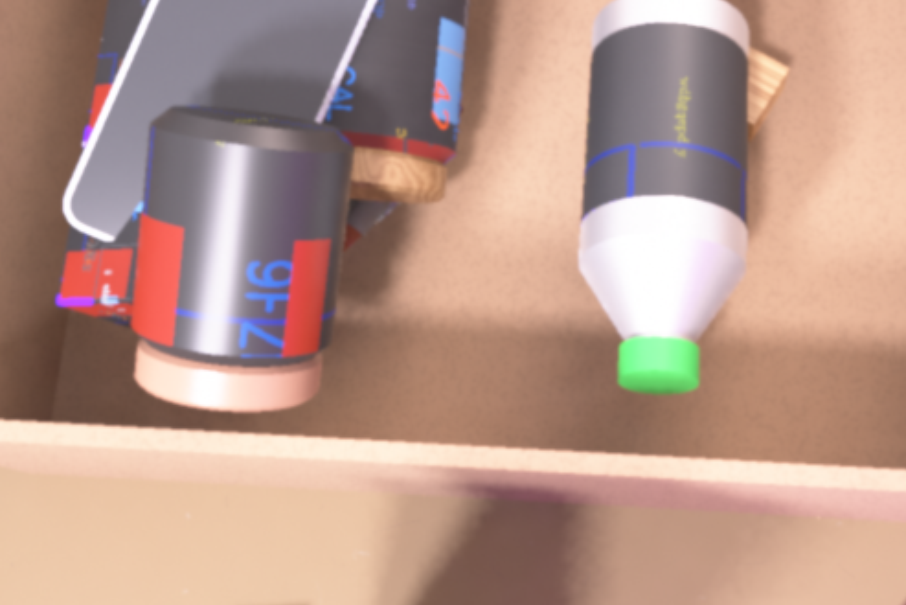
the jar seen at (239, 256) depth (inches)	16.6
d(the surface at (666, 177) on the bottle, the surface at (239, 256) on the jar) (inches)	6.1
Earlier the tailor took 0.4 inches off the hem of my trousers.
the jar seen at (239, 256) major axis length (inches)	3.9
